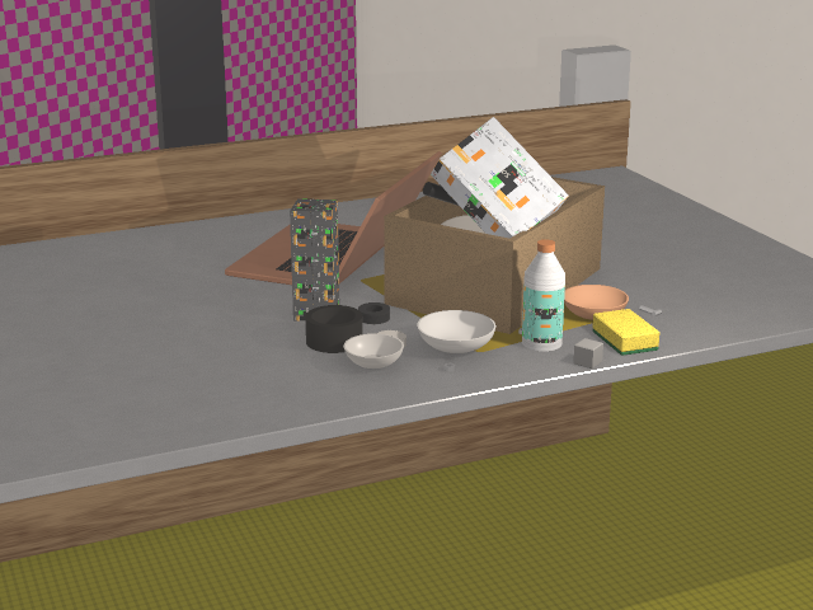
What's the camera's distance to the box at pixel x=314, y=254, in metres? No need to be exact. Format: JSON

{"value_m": 2.3}

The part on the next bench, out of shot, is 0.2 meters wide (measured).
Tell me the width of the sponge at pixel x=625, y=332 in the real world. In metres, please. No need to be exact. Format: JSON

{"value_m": 0.1}

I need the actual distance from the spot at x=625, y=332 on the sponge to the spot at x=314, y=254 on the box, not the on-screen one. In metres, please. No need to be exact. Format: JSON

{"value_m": 0.6}

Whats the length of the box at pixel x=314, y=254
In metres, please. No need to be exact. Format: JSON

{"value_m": 0.2}

